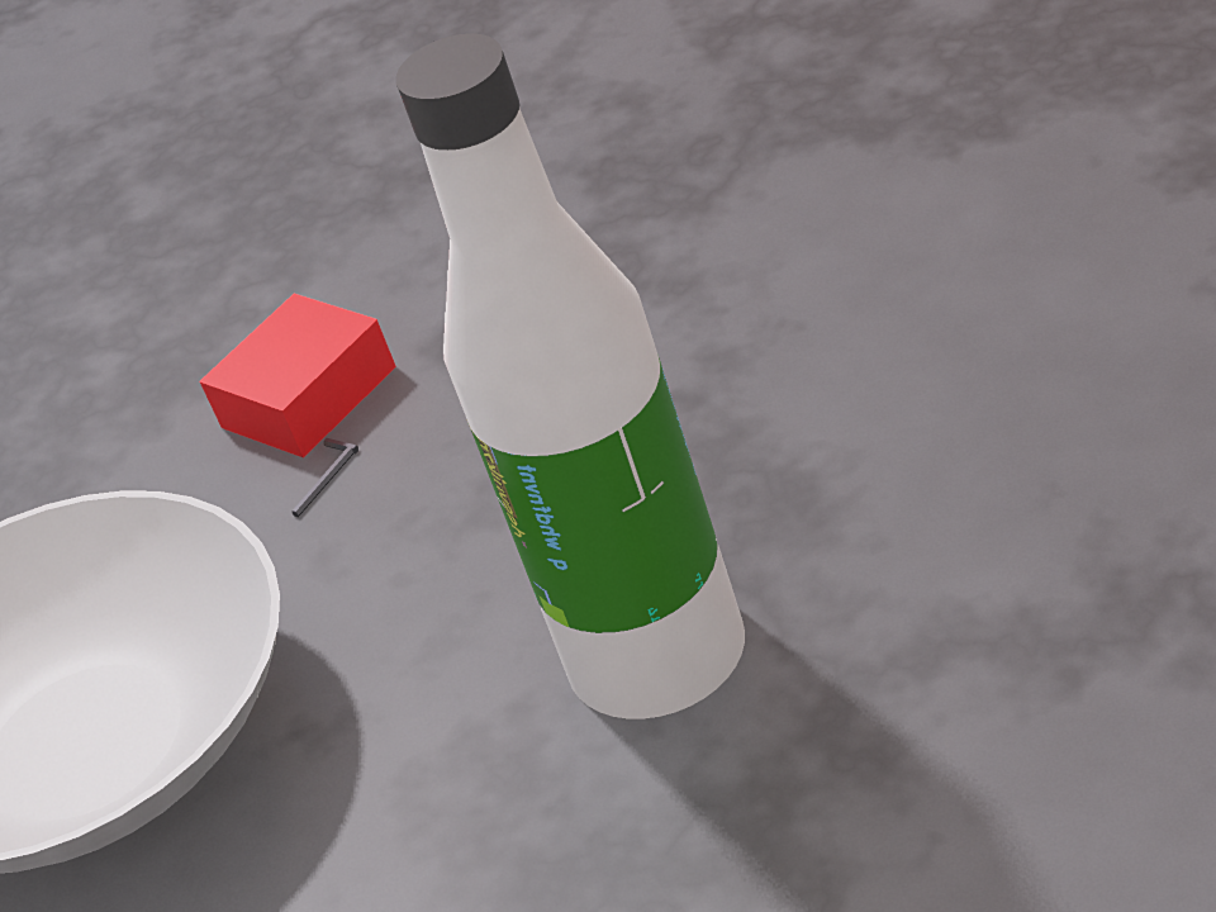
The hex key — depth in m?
Around 0.949 m
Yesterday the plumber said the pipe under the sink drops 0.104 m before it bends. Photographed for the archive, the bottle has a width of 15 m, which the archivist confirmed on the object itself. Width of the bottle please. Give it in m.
That 15 m doesn't fit this picture. I'd estimate 0.059 m.
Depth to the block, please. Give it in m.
Around 0.963 m
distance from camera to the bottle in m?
Around 0.736 m
